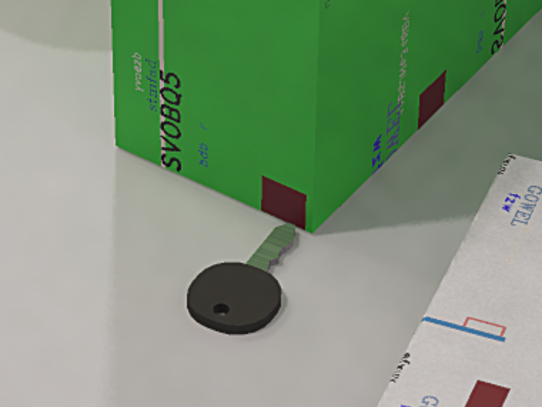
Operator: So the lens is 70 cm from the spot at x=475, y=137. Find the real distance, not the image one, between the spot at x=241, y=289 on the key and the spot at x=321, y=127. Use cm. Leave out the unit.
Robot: 4.3
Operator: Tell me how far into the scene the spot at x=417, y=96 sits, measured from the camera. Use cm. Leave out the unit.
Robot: 69.2
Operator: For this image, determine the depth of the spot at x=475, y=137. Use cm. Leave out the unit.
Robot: 70
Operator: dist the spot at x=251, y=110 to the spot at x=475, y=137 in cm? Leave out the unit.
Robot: 7.2
